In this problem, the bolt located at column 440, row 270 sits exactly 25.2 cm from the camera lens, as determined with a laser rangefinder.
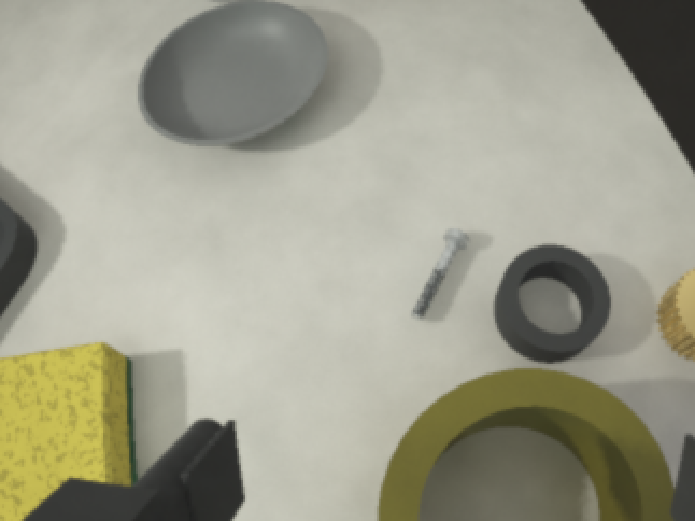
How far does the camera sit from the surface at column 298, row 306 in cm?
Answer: 26
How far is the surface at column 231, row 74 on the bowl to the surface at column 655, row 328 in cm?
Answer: 25.2
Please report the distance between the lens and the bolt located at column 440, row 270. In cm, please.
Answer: 25.2
